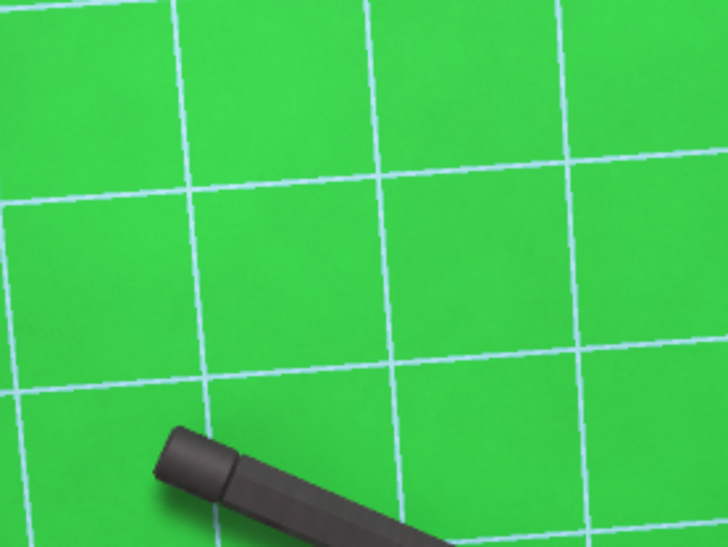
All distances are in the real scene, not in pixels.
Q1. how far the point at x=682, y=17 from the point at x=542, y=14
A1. 2.6cm

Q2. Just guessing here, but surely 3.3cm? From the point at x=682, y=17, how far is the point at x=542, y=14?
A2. 2.6cm

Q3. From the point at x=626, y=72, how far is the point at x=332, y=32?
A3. 5.6cm

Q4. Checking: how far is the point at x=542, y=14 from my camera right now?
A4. 20.3cm

